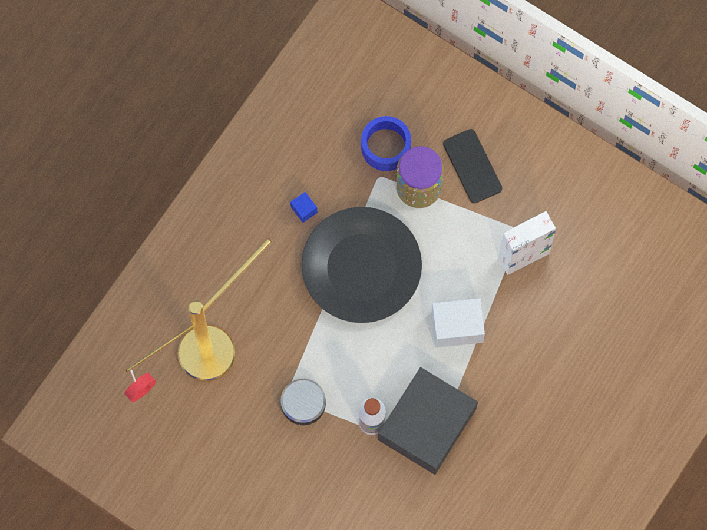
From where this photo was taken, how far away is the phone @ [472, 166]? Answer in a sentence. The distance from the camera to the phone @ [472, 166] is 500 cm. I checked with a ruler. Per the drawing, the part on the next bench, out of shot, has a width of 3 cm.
The camera is 500 cm from the phone @ [472, 166].
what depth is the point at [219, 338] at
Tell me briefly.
Depth: 490 cm.
